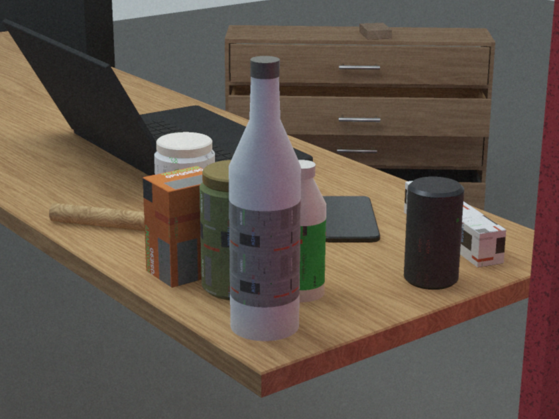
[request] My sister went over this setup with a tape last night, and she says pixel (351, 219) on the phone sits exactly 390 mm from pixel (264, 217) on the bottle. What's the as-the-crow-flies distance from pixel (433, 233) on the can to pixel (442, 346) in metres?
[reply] 1.52
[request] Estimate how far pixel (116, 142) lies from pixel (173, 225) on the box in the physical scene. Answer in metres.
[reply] 0.47
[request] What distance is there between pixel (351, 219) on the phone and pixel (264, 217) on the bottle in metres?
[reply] 0.39
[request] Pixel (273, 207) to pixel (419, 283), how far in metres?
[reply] 0.27
